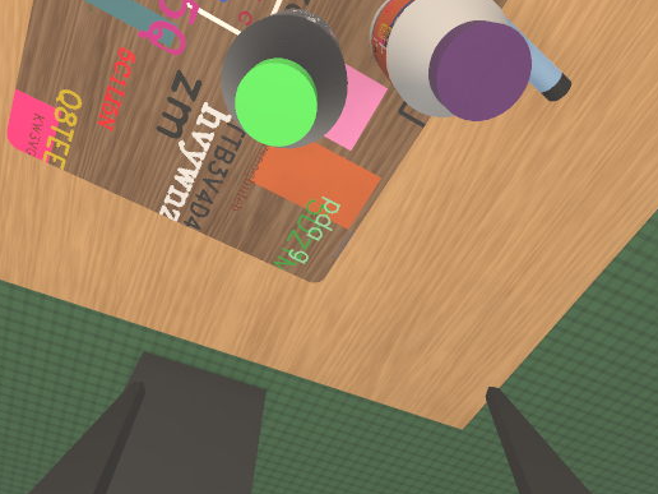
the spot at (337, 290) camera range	36.2 cm.
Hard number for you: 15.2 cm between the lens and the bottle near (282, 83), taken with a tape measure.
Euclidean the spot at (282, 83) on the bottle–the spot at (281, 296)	21.6 cm.
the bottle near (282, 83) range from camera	15.2 cm.
